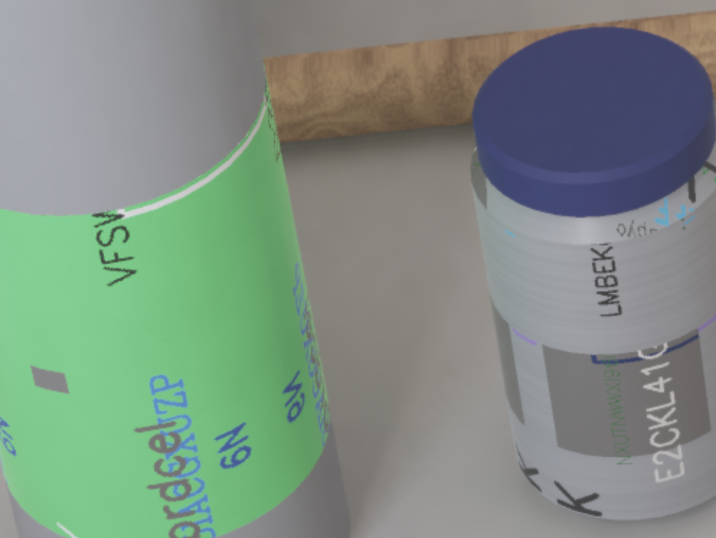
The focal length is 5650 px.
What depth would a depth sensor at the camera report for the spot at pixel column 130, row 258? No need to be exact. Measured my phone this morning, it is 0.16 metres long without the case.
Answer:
The depth is 1.4 metres.
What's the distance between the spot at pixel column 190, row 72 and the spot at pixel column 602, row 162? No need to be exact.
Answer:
About 0.1 metres apart.
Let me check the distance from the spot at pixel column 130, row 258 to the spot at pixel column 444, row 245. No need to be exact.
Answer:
Roughly 0.2 metres in a straight line.
